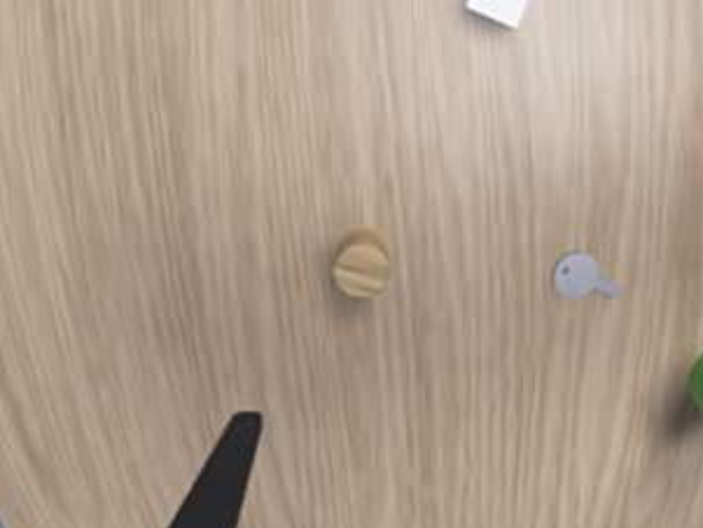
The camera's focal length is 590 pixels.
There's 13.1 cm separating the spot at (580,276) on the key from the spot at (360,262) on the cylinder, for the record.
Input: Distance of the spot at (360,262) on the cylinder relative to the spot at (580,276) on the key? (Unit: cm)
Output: 13.1 cm
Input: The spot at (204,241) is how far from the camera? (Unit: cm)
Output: Approximately 32.6 cm
